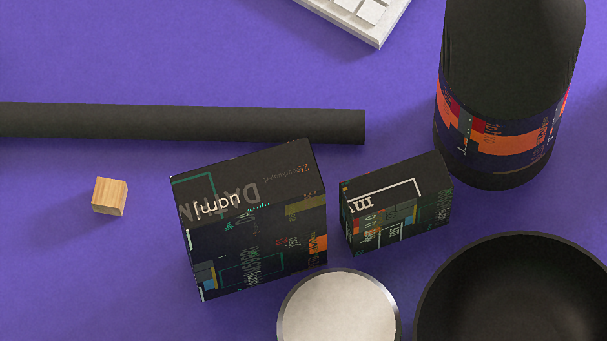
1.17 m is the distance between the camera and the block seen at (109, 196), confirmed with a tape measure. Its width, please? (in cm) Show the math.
Depth ≈ 117.0 cm (given)
Edges: (93, 193), (125, 199)
Apparent size = sqrt((125 - 93)^2 + (199 - 193)^2) = 33 px
Focal length ≈ 2350 px
Real size = depth * apparent size / focal length = 117.0 * 33 / 2350 = 1.6 cm
